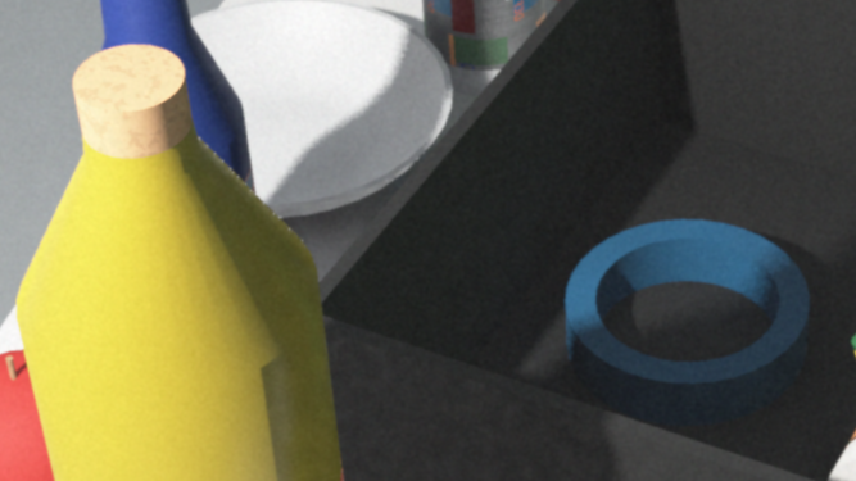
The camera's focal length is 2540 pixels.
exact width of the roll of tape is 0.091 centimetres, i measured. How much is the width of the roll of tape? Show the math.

0.091 centimetres can't be right, so I'll go by the picture.
Distance from the camera ≈ 103.8 cm
Endpoints: (566, 322), (807, 322)
Size in pixels = 807 − 566 = 241 px
True size = distance from the camera × size in pixels ÷ focal length = 103.8 × 241 ÷ 2540 = 9.8 cm
